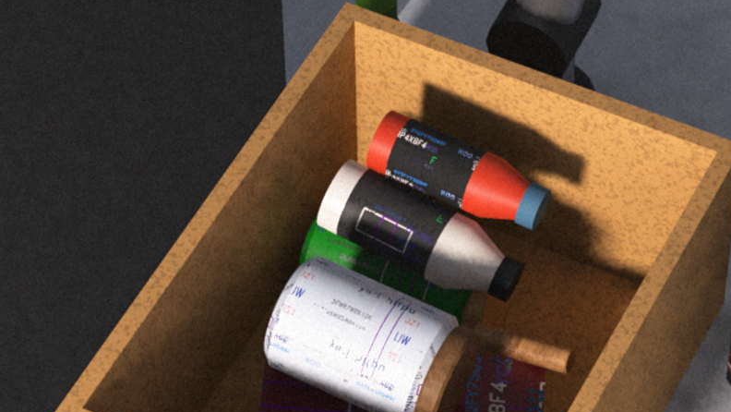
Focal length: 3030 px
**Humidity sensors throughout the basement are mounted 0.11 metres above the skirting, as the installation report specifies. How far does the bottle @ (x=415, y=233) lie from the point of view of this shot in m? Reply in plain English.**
The distance from the camera to the bottle @ (x=415, y=233) is 2.05 metres.

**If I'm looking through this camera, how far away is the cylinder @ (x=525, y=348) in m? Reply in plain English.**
The depth at the cylinder @ (x=525, y=348) is 2.04 metres.

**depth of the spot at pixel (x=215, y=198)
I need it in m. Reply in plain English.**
The spot at pixel (x=215, y=198) has a depth from the camera of 2.01 metres.

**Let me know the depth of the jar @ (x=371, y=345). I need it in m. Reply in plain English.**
The depth at the jar @ (x=371, y=345) is 1.95 metres.

